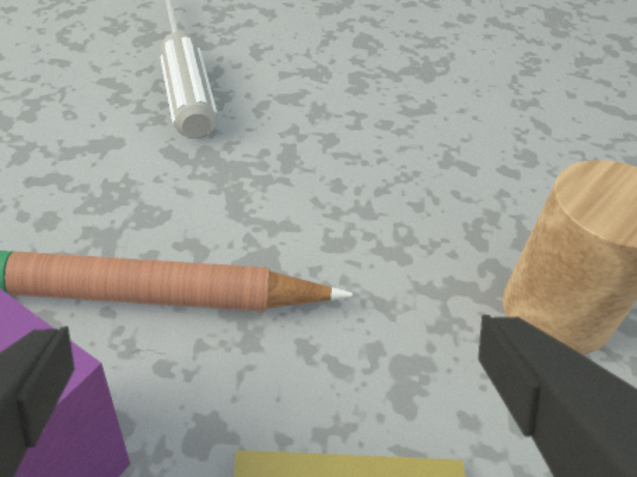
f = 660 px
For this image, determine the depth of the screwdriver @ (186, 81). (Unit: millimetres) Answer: 330 mm
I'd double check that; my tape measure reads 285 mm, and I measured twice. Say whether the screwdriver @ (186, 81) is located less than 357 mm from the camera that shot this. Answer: yes
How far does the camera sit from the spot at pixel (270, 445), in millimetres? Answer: 194 mm
